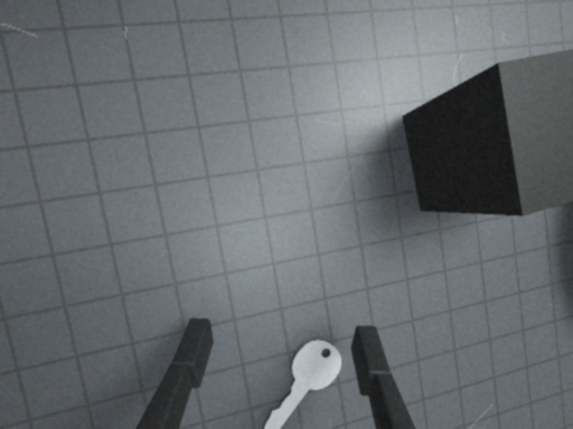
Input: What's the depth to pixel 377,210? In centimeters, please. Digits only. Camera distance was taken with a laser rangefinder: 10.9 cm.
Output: 10.9
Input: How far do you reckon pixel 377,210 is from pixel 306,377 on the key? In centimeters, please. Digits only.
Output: 7.5
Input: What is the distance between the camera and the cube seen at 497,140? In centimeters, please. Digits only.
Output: 7.3
